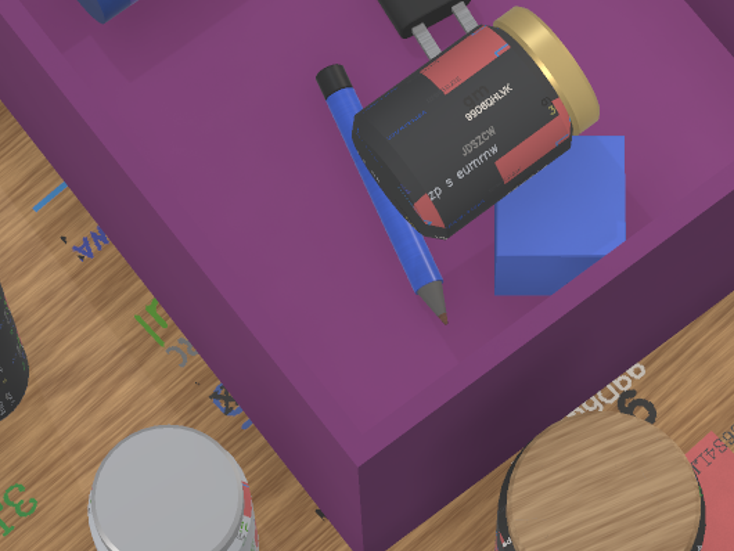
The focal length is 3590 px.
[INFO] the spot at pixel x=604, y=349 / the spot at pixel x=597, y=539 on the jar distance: 12 centimetres.
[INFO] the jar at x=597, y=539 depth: 151 centimetres.
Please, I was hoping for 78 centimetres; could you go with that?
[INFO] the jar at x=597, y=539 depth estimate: 151 centimetres.
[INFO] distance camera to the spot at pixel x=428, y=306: 167 centimetres.
